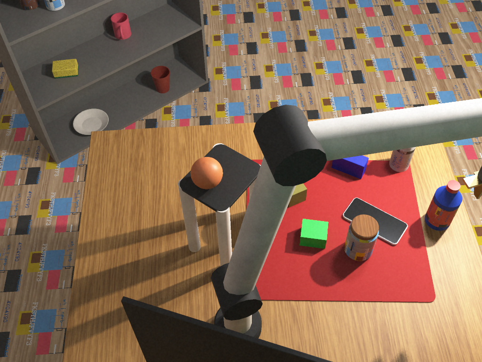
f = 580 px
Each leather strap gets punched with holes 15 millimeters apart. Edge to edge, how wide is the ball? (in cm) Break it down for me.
Depth ≈ 118.1 cm
Opposite edges: (190, 172), (222, 172)
Size in the image = 222 - 190 = 32 px
True size = depth · size in the image / focal length = 118.1 · 32 / 580 = 6.5 cm
